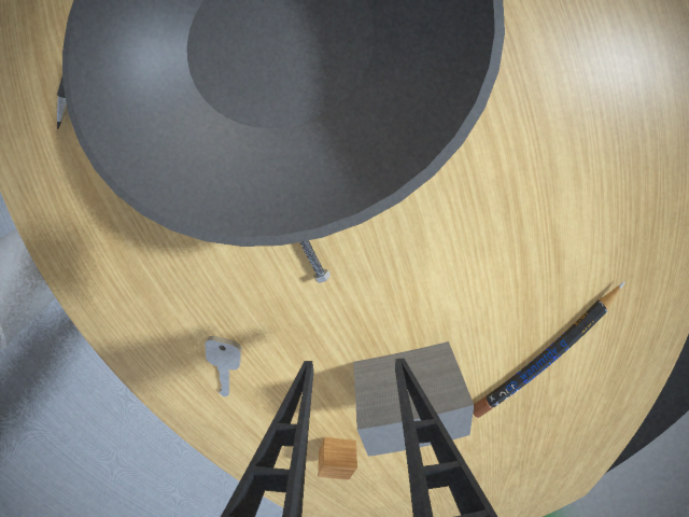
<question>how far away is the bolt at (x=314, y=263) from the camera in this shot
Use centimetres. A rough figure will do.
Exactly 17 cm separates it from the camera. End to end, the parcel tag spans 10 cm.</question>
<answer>17</answer>
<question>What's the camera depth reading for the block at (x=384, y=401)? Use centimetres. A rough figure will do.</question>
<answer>18</answer>
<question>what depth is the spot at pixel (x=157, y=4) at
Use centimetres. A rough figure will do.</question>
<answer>9</answer>
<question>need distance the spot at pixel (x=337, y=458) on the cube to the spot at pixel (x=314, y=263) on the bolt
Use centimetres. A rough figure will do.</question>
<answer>20</answer>
